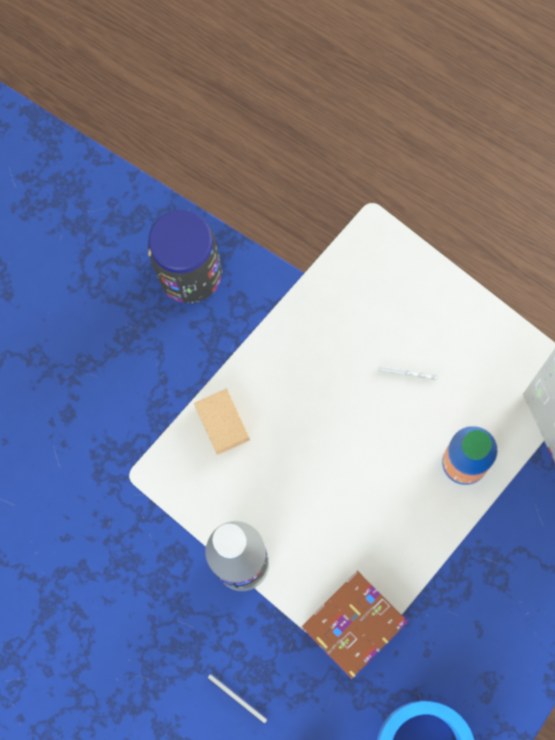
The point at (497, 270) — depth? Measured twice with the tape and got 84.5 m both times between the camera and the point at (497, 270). I think there's been a mix-up: it looks like 84.5 inches, not 84.5 m.
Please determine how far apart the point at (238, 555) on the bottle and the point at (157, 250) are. ~14.4 inches
